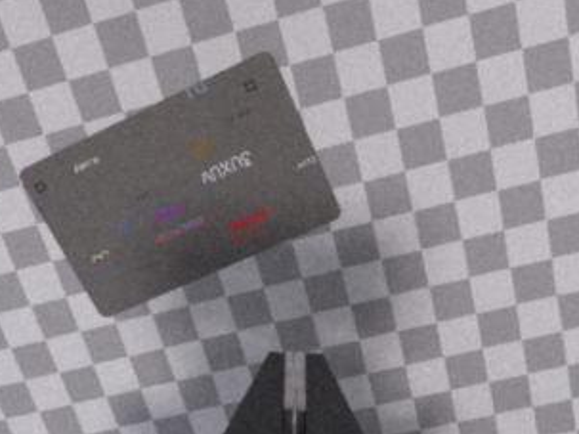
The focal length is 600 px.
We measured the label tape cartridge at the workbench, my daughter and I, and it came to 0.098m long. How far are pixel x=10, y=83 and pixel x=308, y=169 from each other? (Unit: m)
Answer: approximately 0.091 m
